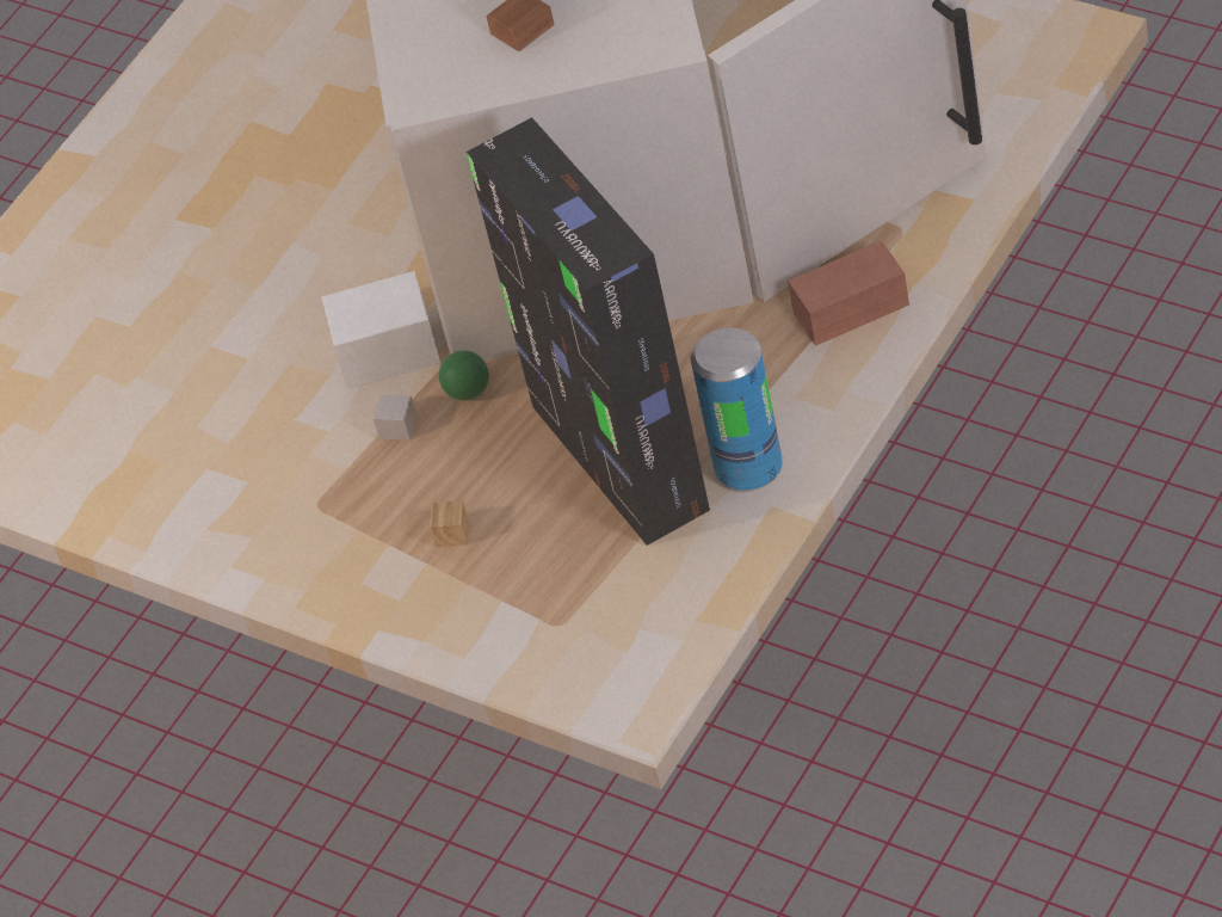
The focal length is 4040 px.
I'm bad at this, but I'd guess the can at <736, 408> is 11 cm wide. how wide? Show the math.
Depth ~ 302.4 cm
Endpoints: (703, 416), (770, 402)
Apparent size = sqrt((770 - 703)**2 + (416 - 402)**2) = 68 px
Physical size = depth * apparent size / focal length = 302.4 * 68 / 4040 = 5.1 cm
